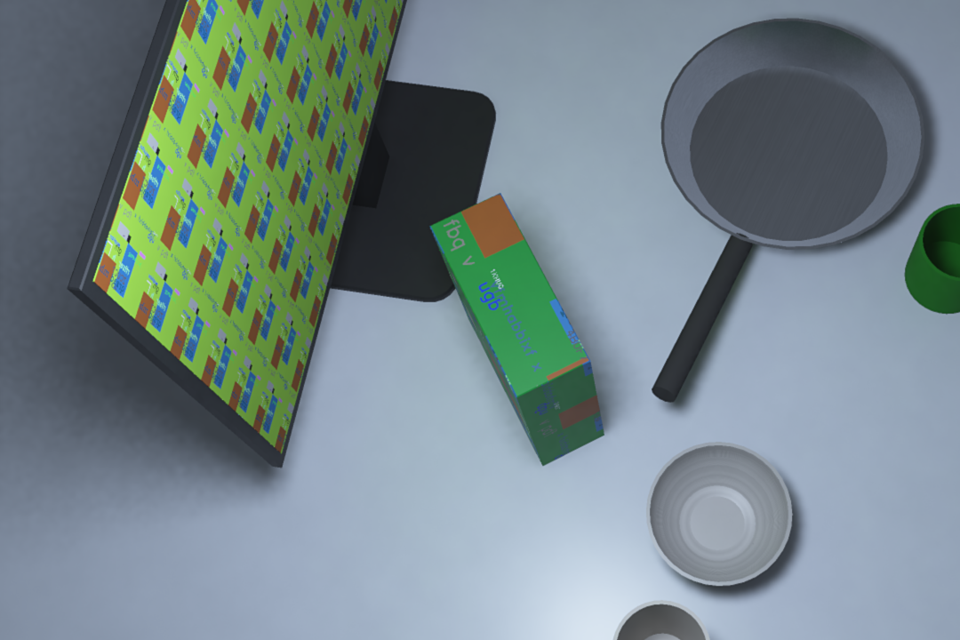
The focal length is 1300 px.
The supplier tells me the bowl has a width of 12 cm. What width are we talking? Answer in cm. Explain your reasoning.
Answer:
Real size = 12.0 cm, as given
So the width is 12.0 cm.
